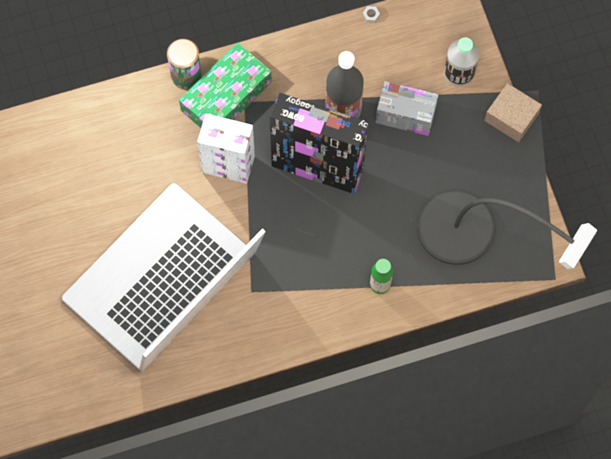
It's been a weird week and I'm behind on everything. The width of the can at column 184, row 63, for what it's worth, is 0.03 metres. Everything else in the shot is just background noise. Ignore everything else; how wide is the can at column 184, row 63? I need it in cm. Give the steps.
True size ≈ 3.0 cm, as given
There's nothing to calculate: the width is 3.0 cm.
